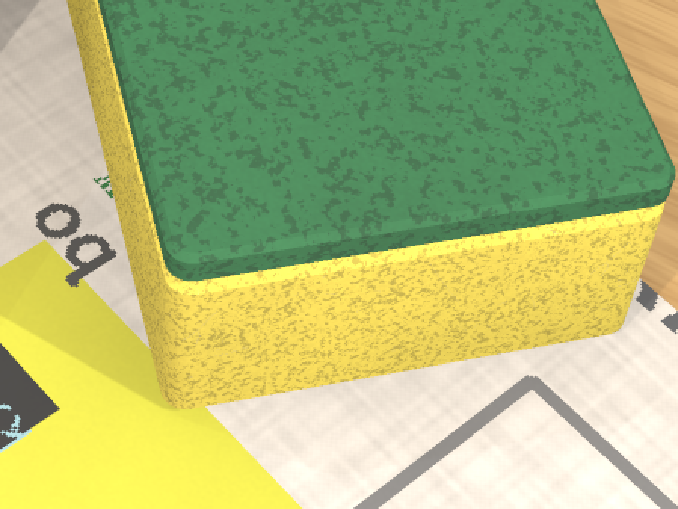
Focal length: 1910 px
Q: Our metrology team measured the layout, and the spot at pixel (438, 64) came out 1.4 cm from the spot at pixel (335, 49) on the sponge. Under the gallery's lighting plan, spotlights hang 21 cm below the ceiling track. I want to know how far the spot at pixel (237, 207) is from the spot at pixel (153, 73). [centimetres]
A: Between the spot at pixel (237, 207) and the spot at pixel (153, 73), the distance is 2.5 cm.
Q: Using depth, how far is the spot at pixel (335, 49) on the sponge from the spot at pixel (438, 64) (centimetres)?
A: In the real scene, the spot at pixel (335, 49) on the sponge and the spot at pixel (438, 64) are separated by 1.4 cm, point to point.
